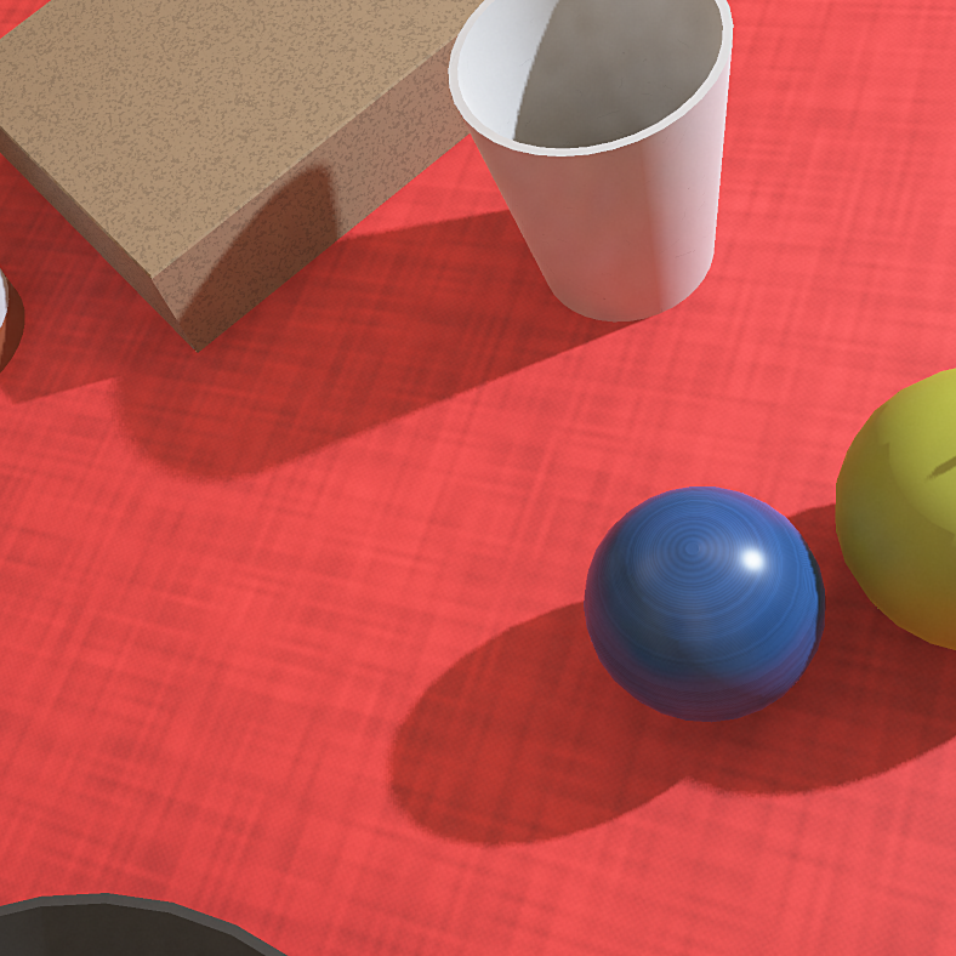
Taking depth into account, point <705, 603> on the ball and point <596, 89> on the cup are 21.1 cm apart.
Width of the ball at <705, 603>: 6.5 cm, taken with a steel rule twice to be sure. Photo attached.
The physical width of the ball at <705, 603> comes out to 6.5 cm.
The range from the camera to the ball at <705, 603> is 40.5 cm.
